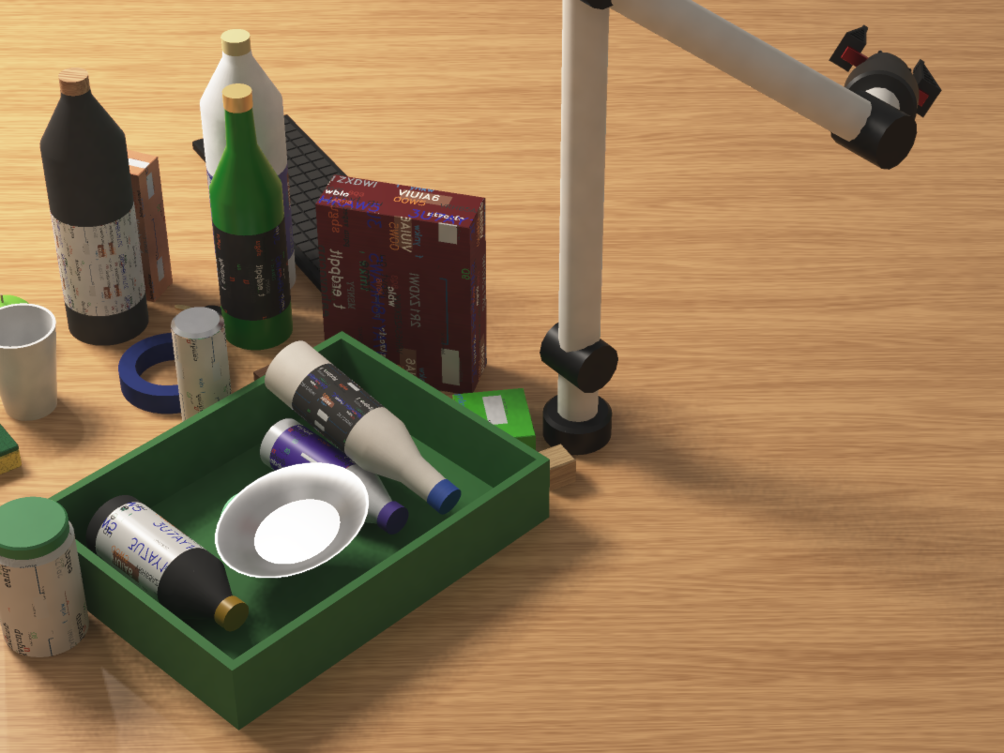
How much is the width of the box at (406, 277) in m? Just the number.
0.17
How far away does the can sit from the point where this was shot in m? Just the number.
2.17
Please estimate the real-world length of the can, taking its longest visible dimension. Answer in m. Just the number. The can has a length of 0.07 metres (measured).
0.07
